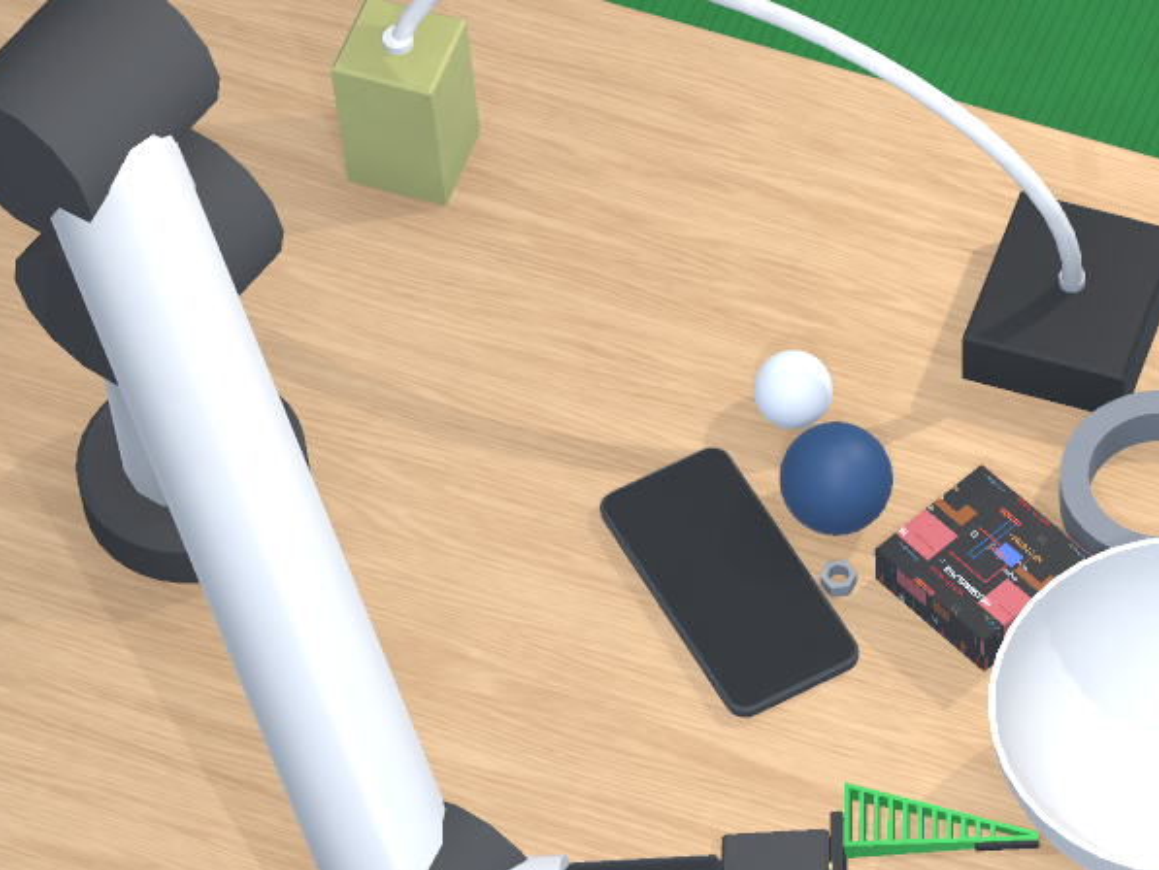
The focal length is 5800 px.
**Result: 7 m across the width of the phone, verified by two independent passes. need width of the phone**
It looks closer to 7 centimetres, so I'd double-check that 7 m.

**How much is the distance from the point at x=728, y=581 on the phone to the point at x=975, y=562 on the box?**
Close to 12 centimetres.

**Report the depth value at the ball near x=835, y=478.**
It's about 286 centimetres away.

